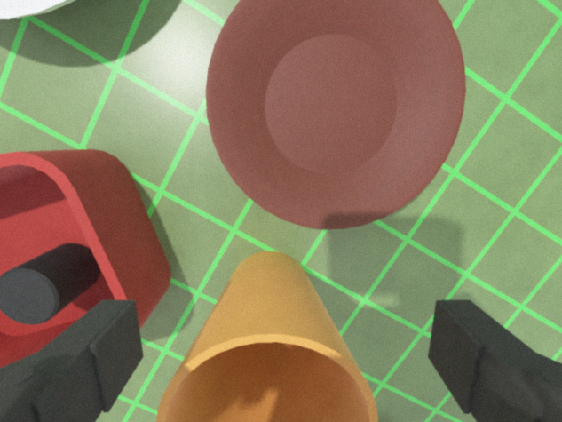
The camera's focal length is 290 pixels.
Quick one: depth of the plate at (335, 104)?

about 17.4 centimetres

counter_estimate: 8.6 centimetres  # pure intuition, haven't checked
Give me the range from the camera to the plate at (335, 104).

about 17.4 centimetres

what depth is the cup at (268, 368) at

about 17 centimetres

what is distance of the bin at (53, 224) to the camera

about 18.6 centimetres

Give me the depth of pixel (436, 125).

about 16.8 centimetres

